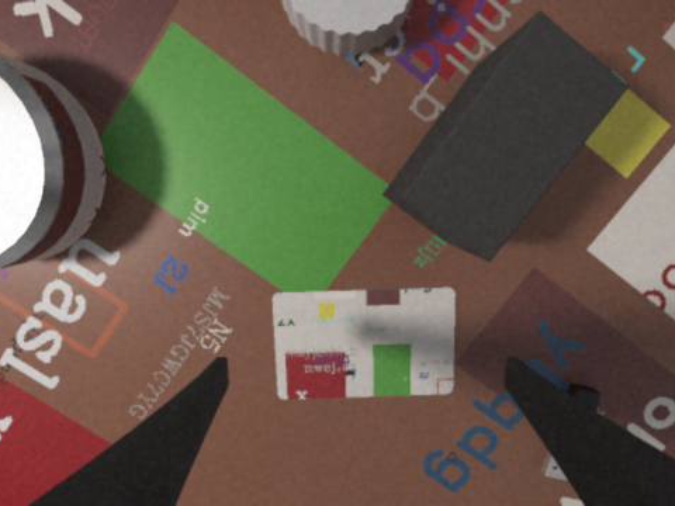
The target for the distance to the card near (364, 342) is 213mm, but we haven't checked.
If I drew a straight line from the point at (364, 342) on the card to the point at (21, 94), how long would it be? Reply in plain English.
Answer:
roughly 164mm
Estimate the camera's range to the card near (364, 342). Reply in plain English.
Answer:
The camera is 182mm from the card near (364, 342).
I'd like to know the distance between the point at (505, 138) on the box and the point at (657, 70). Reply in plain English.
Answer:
About 108mm.
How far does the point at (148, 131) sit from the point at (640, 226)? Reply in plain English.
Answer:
227mm
